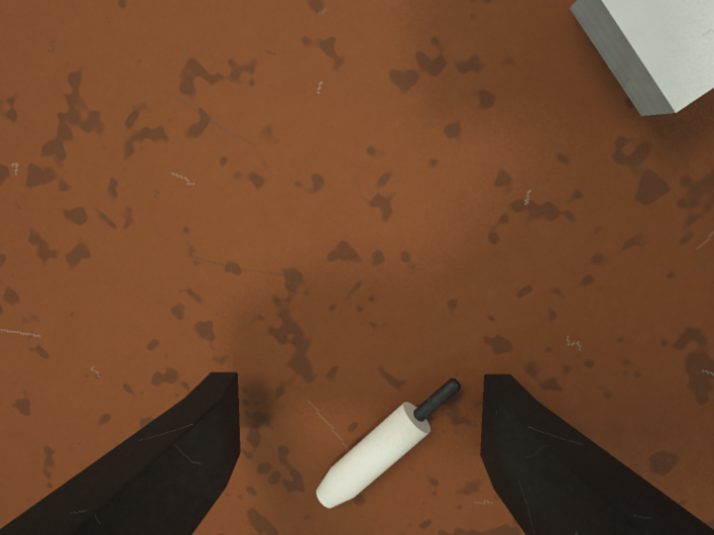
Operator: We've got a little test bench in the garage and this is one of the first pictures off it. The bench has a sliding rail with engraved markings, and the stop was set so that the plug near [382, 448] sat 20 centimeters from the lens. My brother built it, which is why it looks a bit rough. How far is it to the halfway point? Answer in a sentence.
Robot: Going by the figure you gave, it's 10 centimeters.
